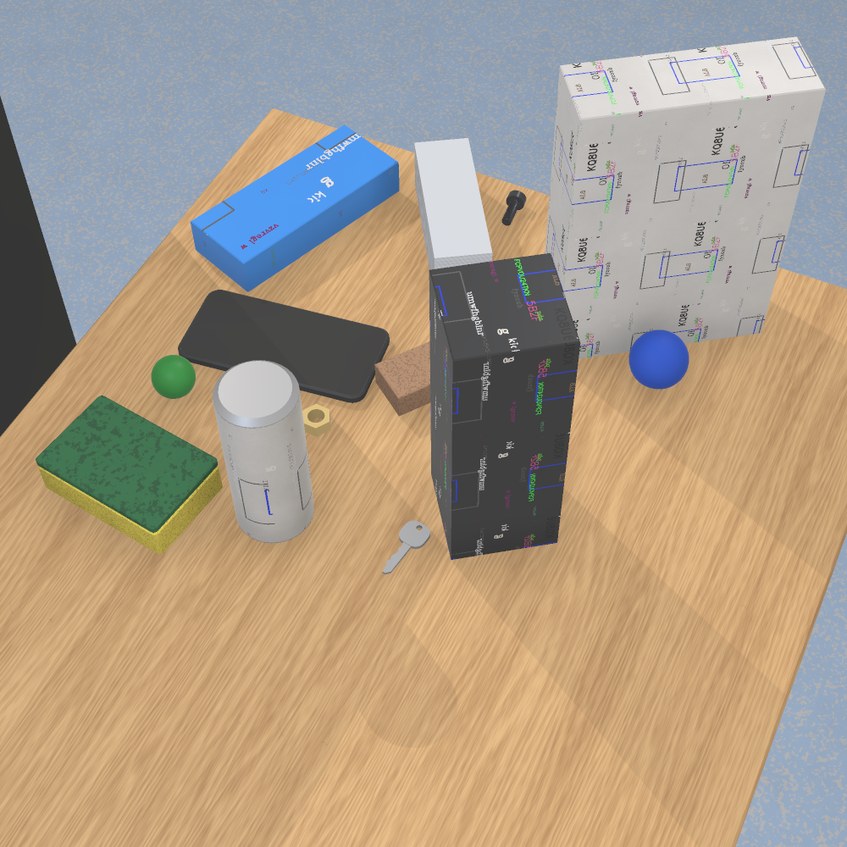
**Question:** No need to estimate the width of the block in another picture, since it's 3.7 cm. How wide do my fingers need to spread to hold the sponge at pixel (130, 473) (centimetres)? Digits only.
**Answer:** 7.4

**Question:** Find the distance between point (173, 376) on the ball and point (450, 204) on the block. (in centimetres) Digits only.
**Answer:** 25.2

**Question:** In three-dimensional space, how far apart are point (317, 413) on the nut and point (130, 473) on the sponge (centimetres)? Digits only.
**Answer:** 14.2

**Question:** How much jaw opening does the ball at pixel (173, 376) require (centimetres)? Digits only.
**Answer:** 3.1

